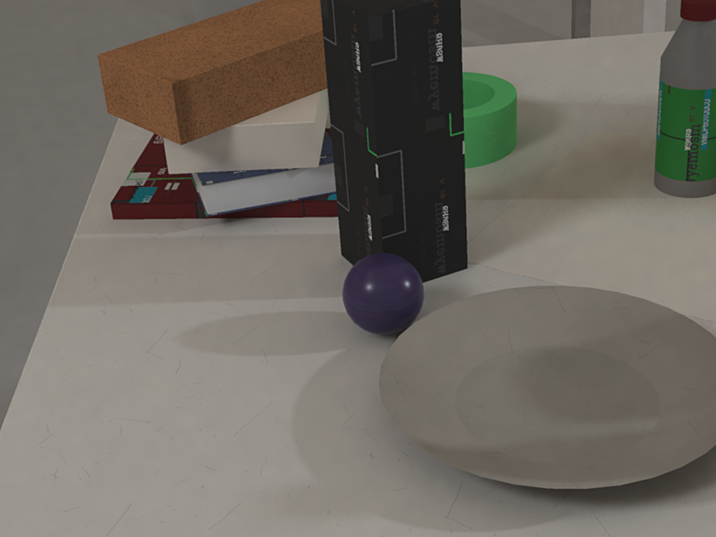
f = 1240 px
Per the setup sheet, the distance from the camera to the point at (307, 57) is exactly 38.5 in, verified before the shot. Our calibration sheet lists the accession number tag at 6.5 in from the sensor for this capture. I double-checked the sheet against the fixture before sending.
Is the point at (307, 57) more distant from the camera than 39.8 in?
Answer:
no
